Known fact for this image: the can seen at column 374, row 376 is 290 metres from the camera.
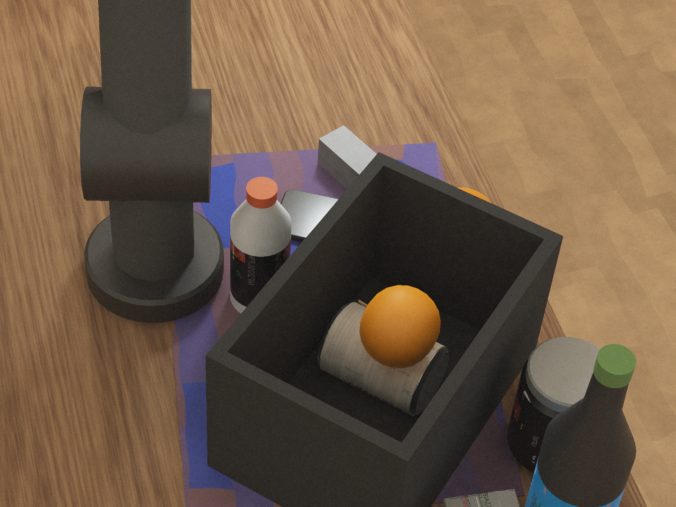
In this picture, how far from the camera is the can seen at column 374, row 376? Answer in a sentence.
About 1.4 metres, going by the photo. Is 290 metres a typo?
